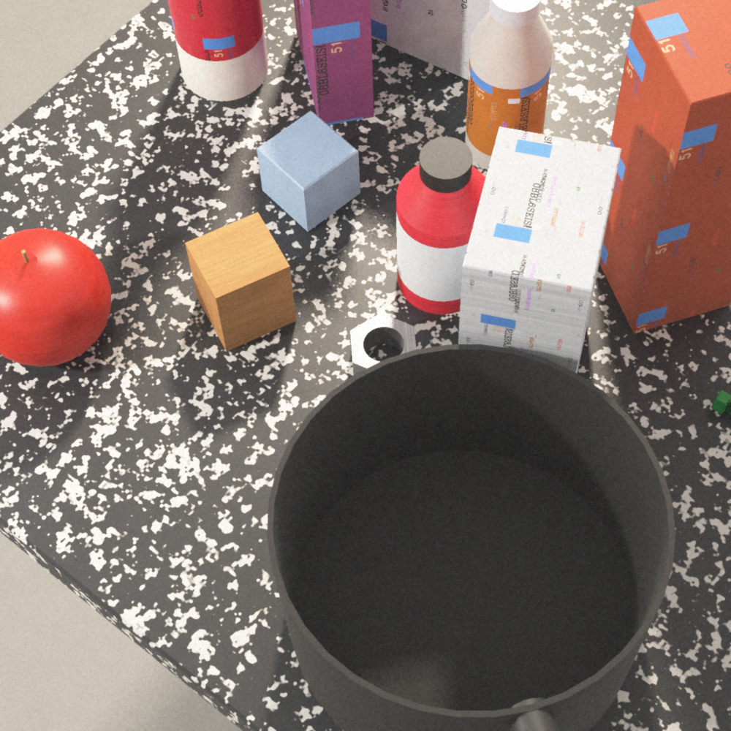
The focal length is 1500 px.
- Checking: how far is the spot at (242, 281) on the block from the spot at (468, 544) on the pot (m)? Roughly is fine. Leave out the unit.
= 0.2
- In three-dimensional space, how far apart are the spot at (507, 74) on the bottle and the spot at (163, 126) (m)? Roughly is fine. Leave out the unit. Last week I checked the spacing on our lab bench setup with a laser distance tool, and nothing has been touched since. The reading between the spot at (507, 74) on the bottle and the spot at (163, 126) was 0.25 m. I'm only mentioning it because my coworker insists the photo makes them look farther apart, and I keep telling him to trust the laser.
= 0.25
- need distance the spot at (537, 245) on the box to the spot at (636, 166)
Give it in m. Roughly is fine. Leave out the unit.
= 0.12
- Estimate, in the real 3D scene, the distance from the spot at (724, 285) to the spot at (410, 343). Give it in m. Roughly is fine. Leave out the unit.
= 0.19
